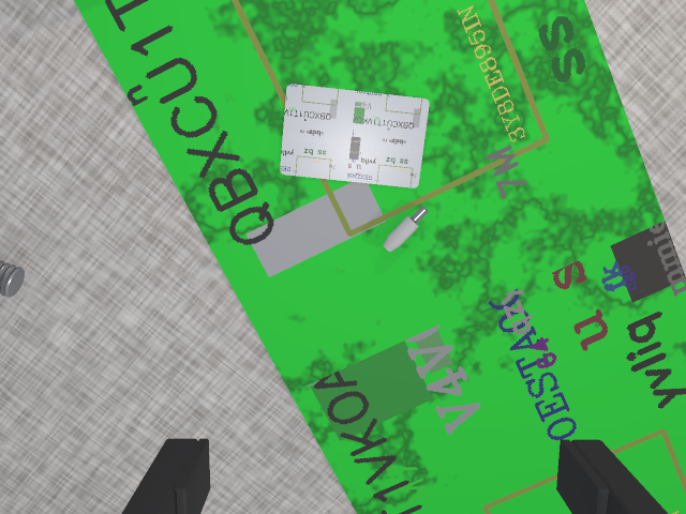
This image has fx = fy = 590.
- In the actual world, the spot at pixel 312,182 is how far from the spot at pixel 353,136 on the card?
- 38 millimetres.
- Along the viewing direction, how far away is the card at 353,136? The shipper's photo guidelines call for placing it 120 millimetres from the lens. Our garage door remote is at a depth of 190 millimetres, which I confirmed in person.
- 355 millimetres.
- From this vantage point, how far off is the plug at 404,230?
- 360 millimetres.
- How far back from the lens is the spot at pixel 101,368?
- 388 millimetres.
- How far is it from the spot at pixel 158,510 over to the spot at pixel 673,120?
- 371 millimetres.
